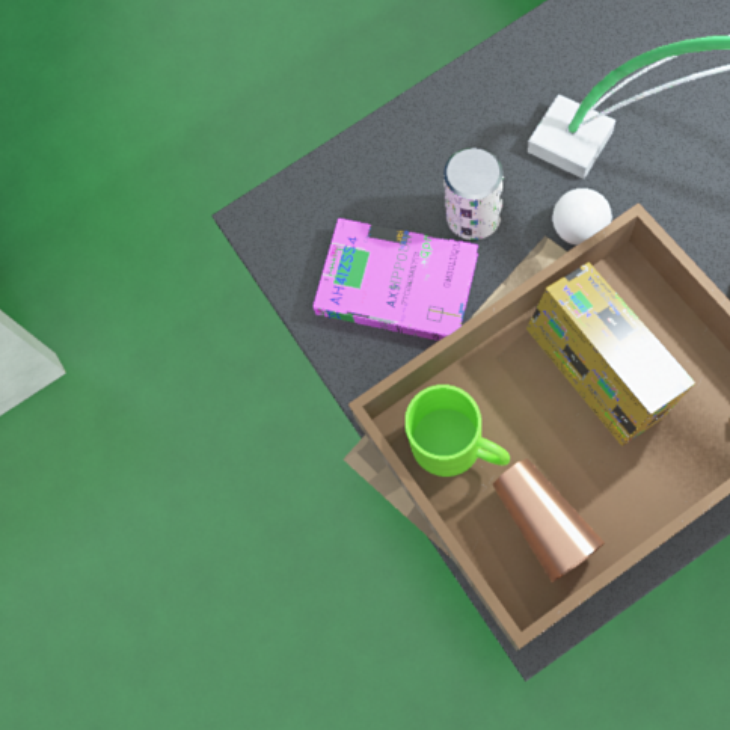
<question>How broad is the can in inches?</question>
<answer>2.4</answer>
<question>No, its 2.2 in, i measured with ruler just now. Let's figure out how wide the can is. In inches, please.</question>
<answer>2.2</answer>
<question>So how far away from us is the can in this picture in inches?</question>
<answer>40.5</answer>
